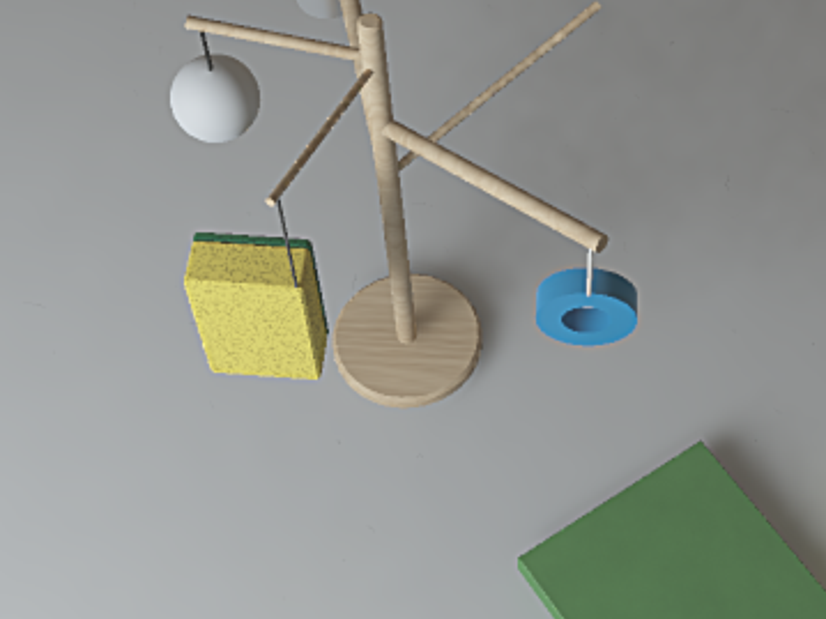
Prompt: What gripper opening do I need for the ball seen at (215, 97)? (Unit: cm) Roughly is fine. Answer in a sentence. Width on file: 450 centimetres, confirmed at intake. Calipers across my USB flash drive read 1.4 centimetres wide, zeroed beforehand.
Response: Roughly 5 centimetres. The 450 centimetres figure must have the wrong number or unit.

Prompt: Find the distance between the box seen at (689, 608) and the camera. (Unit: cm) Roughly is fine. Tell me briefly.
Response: 121 centimetres, roughly.

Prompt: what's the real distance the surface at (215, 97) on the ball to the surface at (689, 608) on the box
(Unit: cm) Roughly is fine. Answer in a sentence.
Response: It's about 48 centimetres.

